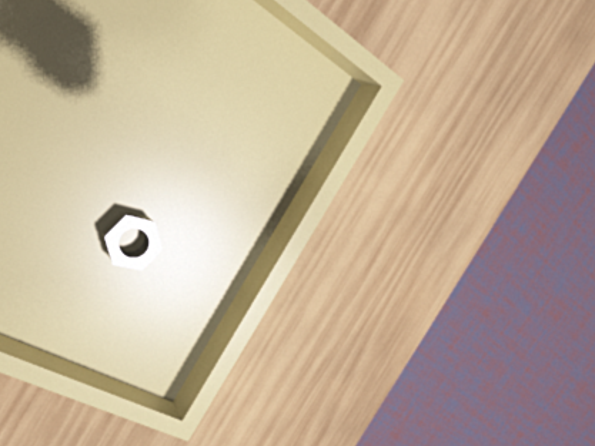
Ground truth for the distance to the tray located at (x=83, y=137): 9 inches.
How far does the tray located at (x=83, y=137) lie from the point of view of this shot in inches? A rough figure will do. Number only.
9
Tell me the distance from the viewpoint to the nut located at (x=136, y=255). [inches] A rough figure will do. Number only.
9
